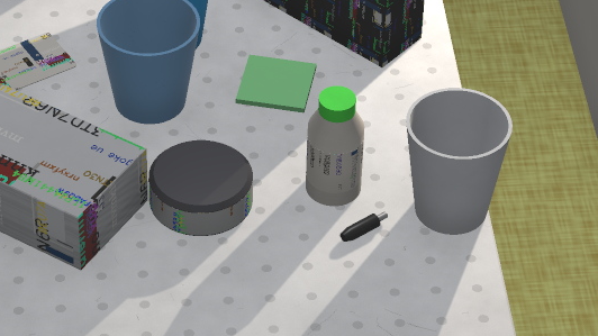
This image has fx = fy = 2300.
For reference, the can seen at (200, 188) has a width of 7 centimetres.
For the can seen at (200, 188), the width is 7 centimetres.
